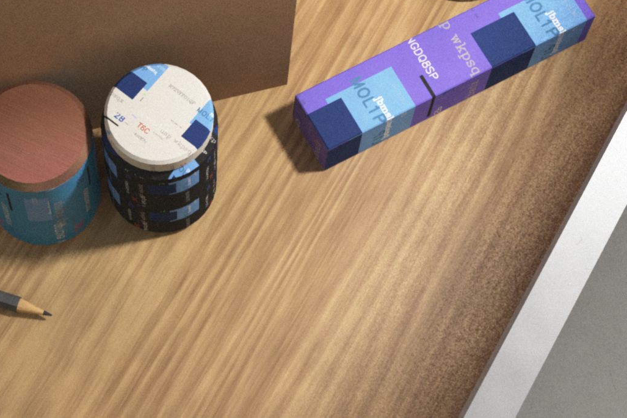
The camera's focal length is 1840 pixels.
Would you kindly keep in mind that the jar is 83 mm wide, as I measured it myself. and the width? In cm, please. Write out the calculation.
True size ≈ 8.3 cm (as stated)
There's nothing to calculate: the width is 8.3 cm.
